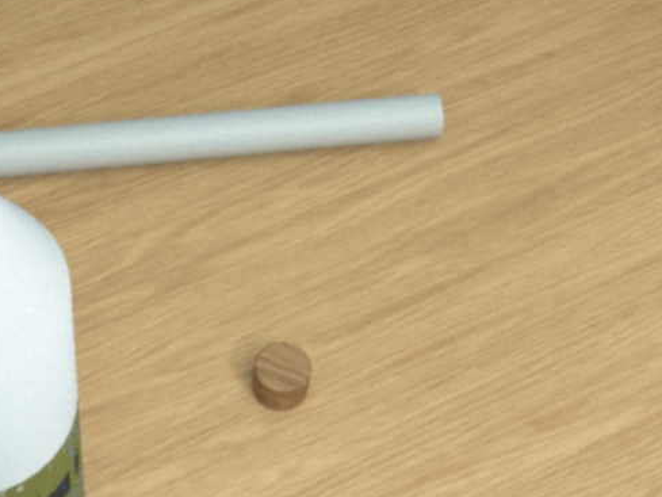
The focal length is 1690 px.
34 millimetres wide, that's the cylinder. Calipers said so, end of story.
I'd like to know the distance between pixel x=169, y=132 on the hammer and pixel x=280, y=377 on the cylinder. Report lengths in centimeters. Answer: about 19.1 cm
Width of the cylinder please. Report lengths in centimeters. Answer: 3.4 cm
